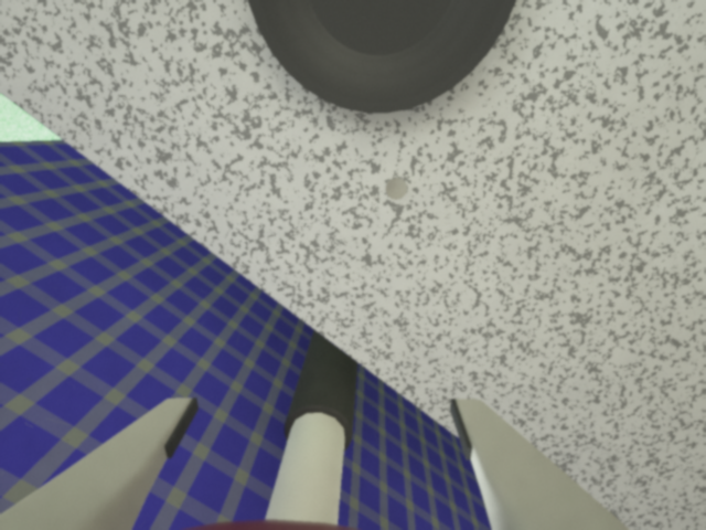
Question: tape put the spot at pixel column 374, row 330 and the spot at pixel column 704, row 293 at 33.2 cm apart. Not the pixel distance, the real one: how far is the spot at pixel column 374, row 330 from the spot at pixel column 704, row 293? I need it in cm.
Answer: 33.2 cm

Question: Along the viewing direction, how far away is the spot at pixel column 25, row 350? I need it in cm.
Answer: 36 cm

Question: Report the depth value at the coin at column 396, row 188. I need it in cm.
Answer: 34.4 cm

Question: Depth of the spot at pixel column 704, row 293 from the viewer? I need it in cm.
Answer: 36.4 cm

